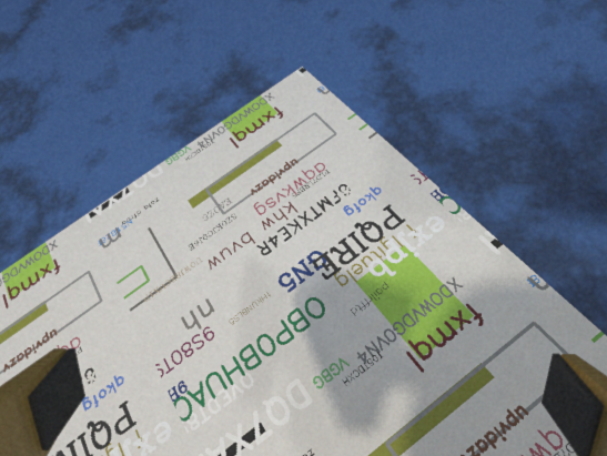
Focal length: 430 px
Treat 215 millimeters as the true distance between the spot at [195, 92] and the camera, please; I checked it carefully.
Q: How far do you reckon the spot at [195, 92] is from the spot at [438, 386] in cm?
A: 17.2
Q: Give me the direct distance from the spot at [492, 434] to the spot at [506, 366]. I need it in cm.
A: 2
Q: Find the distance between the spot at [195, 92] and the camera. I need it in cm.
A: 21.5
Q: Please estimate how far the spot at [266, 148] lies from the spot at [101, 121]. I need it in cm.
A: 9.6
